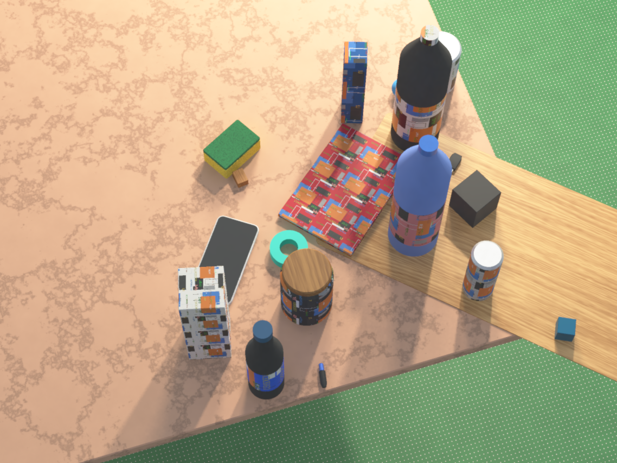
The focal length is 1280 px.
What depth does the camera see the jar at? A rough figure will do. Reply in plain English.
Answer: 205 centimetres from the camera.
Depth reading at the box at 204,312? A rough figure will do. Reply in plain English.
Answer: The camera is 196 centimetres from the box at 204,312.
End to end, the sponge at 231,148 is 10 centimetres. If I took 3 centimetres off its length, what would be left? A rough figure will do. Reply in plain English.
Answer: That comes to 7 centimetres.
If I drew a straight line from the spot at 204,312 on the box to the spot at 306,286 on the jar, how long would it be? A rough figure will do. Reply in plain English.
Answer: I get 19 centimetres.
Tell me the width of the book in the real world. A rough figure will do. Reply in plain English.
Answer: 15 centimetres wide.
